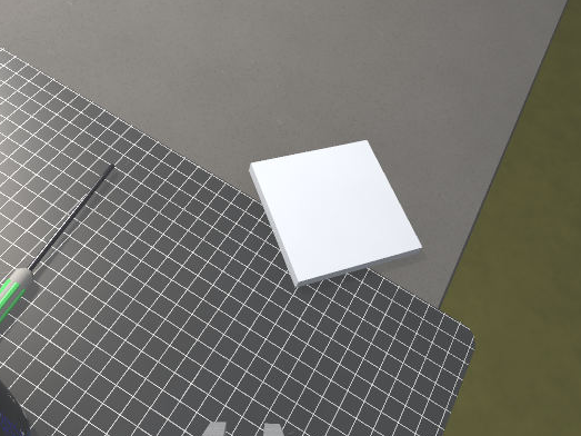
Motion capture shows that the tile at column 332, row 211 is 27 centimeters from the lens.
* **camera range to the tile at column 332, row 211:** 27 centimeters
